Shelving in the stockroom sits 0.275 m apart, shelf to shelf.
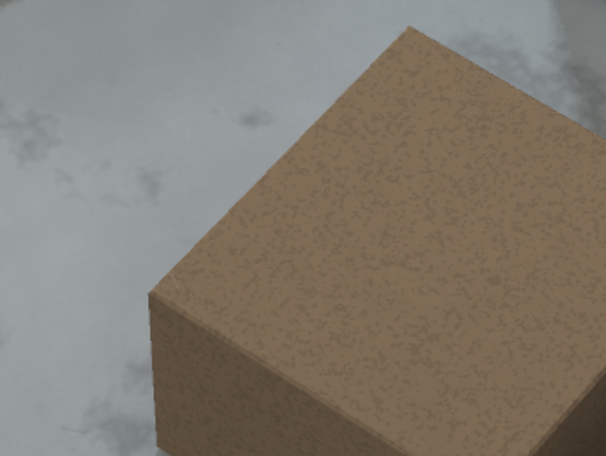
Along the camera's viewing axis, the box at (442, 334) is 0.901 m out.
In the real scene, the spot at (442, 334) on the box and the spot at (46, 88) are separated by 0.16 m, point to point.
